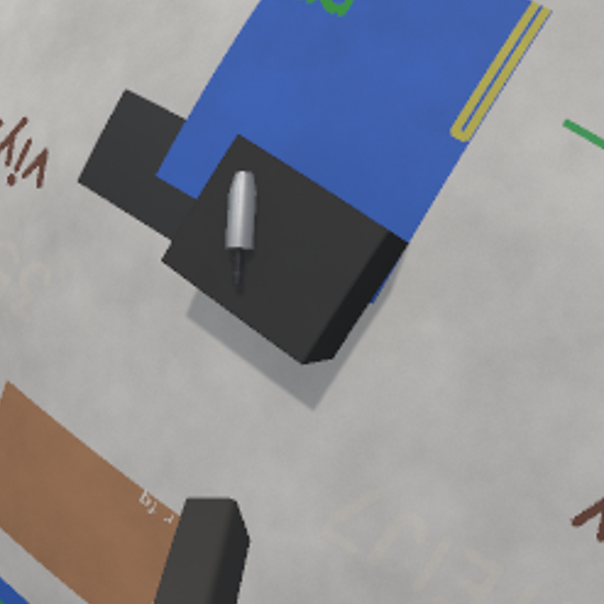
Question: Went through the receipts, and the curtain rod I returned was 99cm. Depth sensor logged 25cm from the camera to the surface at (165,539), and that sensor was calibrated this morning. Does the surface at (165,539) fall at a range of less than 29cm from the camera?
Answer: Yes.

